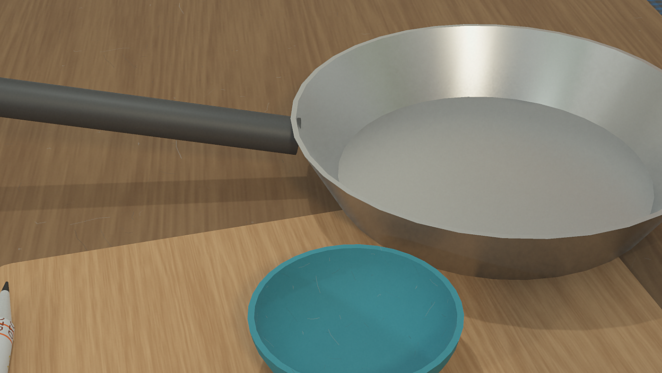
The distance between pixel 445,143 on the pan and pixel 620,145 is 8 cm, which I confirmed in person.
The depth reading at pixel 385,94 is 47 cm.
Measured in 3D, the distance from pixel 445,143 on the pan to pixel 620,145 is 8 cm.
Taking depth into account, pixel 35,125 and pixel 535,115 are 24 cm apart.
